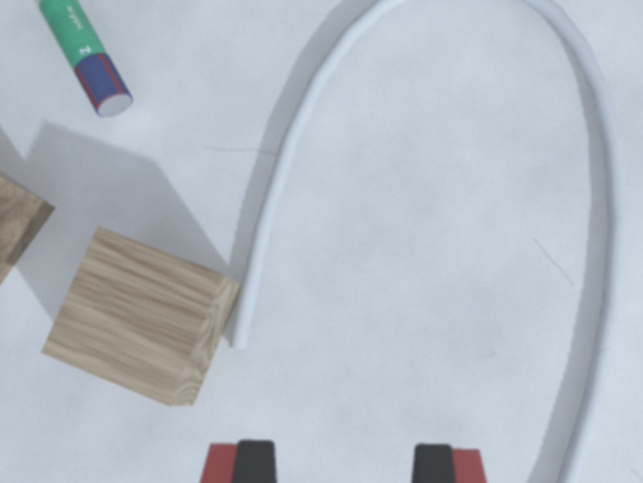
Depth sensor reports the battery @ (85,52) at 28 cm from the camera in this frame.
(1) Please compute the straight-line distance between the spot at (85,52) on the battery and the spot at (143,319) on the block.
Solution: 10.6 cm
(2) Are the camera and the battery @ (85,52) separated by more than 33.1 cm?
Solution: Nope
